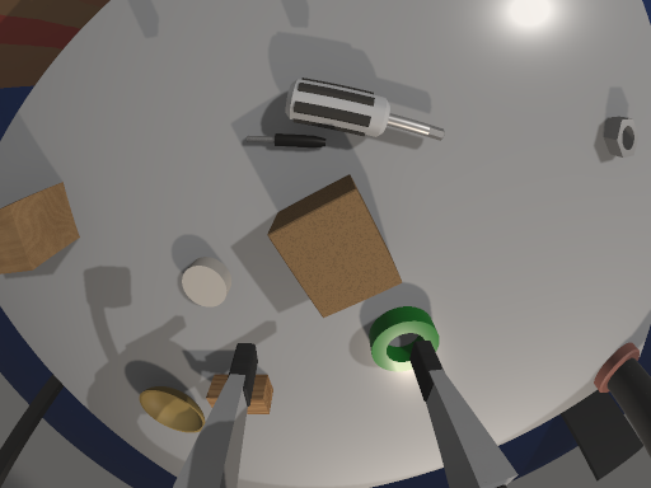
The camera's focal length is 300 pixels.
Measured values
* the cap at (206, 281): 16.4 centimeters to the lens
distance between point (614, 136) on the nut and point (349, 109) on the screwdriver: 17.8 centimeters
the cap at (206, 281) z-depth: 16.4 centimeters
